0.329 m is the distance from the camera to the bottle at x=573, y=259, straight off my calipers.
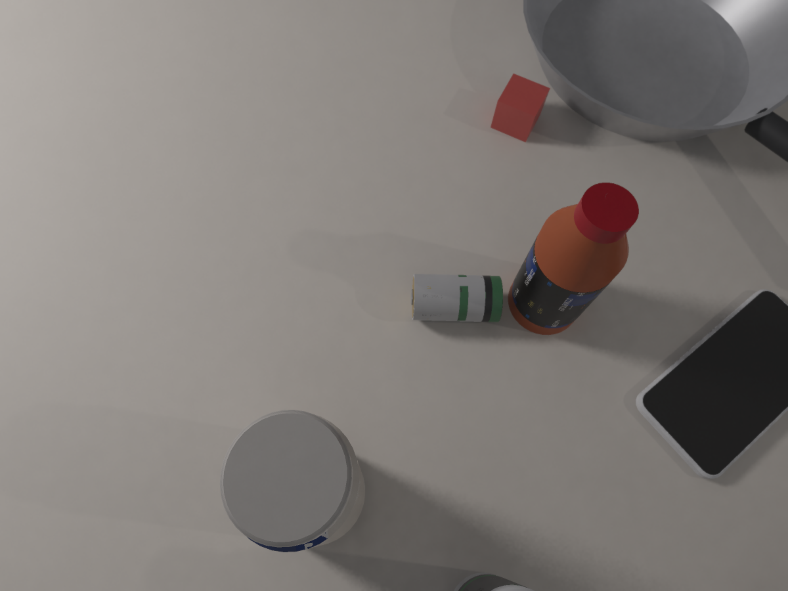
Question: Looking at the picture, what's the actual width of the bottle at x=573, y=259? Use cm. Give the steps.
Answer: Depth ≈ 32.9 cm, as given
Edge pixels: (541, 228), (606, 286)
Apparent size = sqrt((606 - 541)^2 + (286 - 228)^2) = 87 px
Focal length ≈ 560 px
Physical size = depth * apparent size / focal length = 32.9 * 87 / 560 = 5.1 cm
